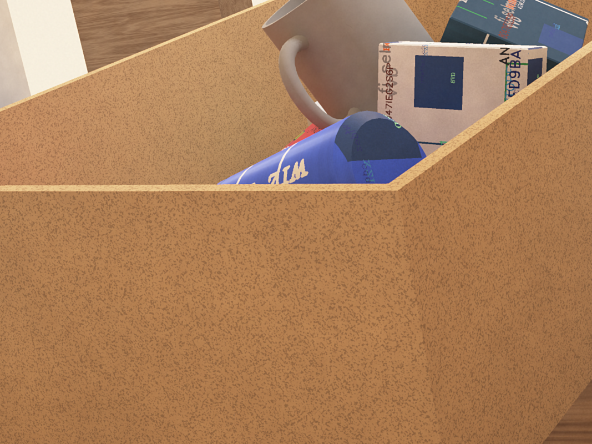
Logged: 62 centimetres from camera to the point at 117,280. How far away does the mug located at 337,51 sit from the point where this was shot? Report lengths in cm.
77.6
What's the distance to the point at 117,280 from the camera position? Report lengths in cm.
62
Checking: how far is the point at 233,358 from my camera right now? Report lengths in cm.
59.7
